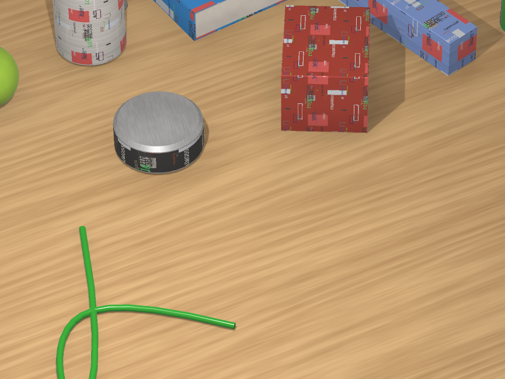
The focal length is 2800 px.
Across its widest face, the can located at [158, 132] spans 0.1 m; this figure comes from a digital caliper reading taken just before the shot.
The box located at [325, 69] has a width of 0.1 m.
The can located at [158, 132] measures 0.1 m across.
